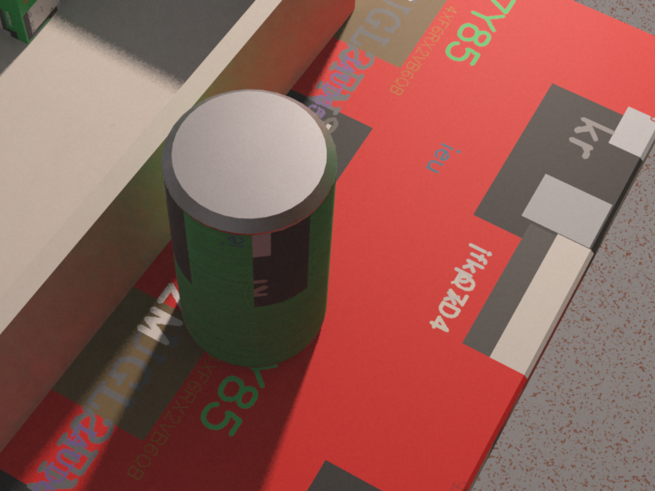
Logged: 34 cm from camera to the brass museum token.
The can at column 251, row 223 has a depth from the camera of 46 cm.
